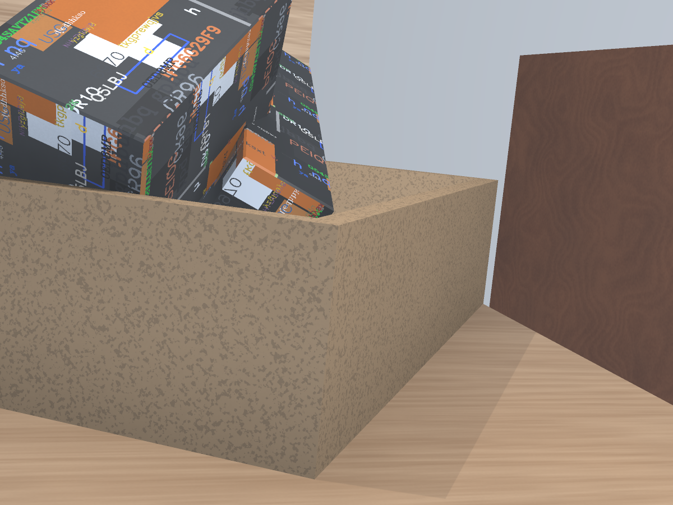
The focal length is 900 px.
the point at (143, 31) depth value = 0.308 m.
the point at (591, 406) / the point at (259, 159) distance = 0.164 m.
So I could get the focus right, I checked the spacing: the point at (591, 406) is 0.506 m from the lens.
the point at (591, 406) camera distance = 0.506 m.
